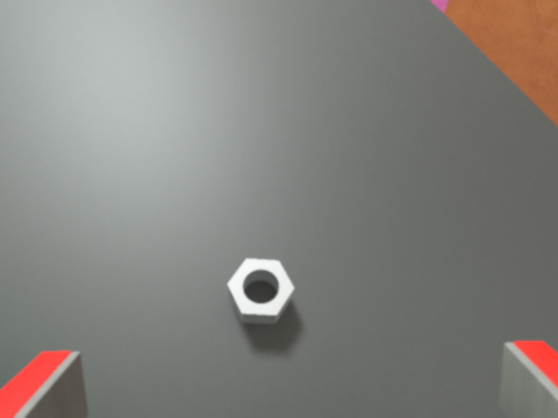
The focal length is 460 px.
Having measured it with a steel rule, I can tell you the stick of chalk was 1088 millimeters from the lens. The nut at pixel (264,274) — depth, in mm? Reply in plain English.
The nut at pixel (264,274) sits about 214 millimeters away.
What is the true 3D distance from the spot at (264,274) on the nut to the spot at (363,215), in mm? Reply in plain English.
Around 66 millimeters.
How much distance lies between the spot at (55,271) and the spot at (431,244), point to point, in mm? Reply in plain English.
Close to 187 millimeters.
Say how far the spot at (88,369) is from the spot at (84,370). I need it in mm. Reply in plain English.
~2 millimeters
